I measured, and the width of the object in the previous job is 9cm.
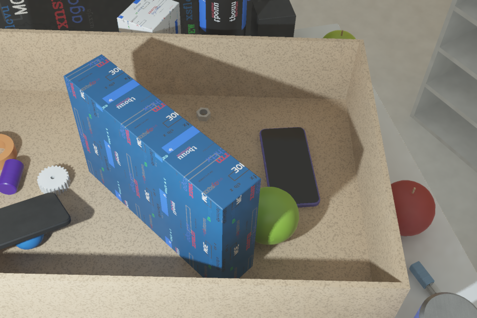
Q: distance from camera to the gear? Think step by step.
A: Real size ≈ 4.4 cm
Edges: (37, 180), (69, 180)
Apparent size = 69 − 37 = 32 px
Focal length ≈ 600 px
Depth = focal length × real size / apparent size = 600 × 4.4 / 32 = 82.5 cm
